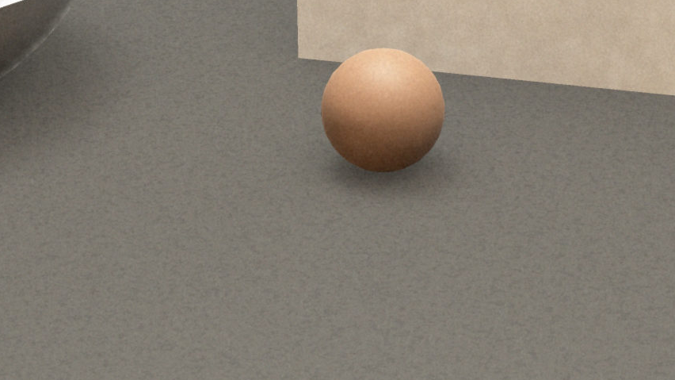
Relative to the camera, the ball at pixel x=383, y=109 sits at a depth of 0.662m.
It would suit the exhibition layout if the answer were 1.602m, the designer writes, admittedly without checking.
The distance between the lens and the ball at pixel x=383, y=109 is 0.662m.
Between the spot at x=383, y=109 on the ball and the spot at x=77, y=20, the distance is 0.174m.
